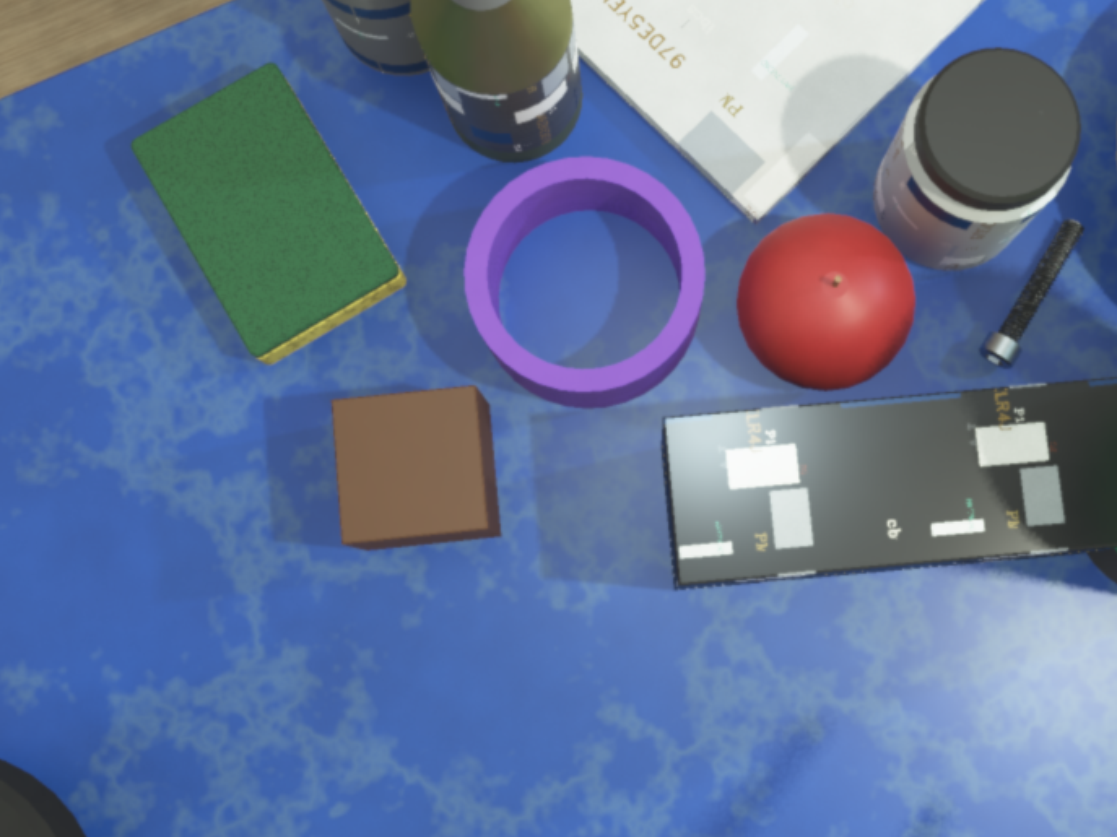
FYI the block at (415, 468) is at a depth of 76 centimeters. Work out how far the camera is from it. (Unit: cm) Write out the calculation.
Depth: about 76.0 cm (from the question)
No estimate is needed, so the answer is 76.0 cm.
